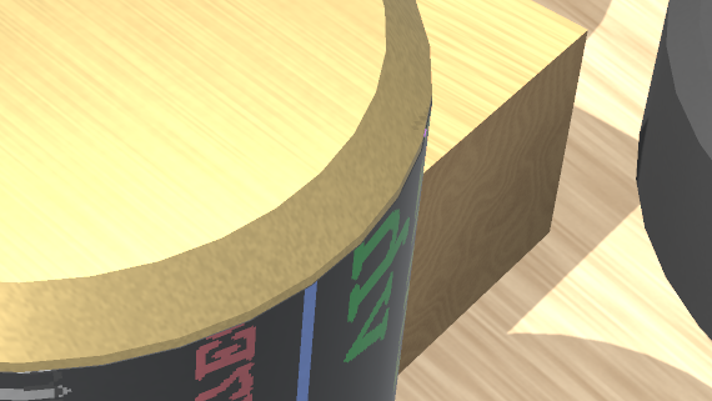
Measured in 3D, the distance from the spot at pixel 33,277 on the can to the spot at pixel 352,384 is 34 mm.
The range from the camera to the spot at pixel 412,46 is 176 mm.
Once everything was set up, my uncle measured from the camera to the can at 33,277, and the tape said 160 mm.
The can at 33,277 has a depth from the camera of 160 mm.
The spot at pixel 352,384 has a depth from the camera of 185 mm.
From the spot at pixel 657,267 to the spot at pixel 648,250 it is 4 mm.
